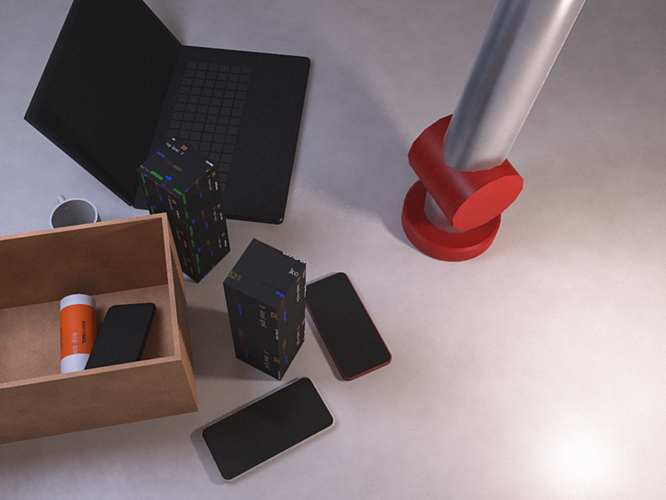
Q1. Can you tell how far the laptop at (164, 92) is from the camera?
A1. 1231 millimeters

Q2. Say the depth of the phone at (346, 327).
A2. 1030 millimeters

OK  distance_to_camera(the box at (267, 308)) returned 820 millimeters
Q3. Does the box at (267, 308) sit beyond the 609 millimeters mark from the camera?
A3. Yes

